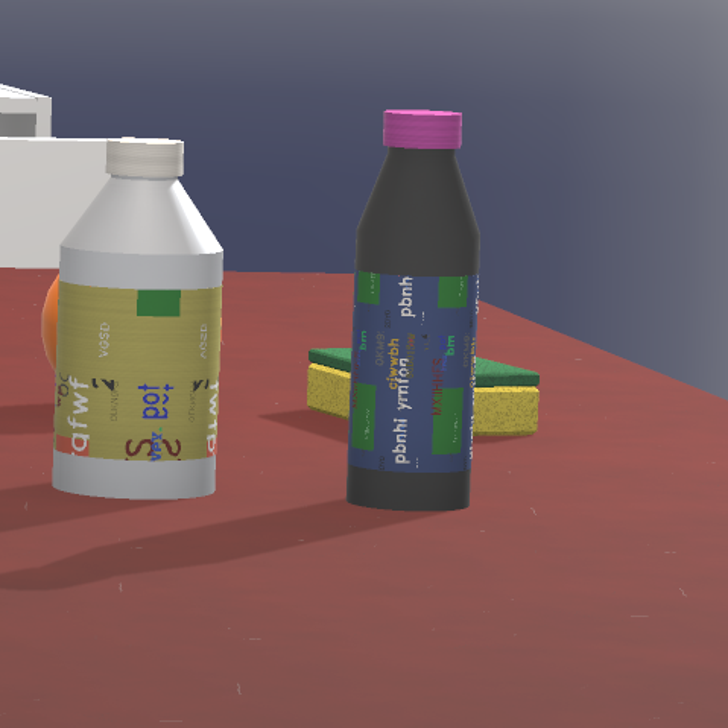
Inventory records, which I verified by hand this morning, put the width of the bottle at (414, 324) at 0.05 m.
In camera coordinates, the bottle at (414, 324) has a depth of 2.09 m.
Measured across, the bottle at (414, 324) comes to 0.05 m.
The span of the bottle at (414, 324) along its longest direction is 0.16 m.
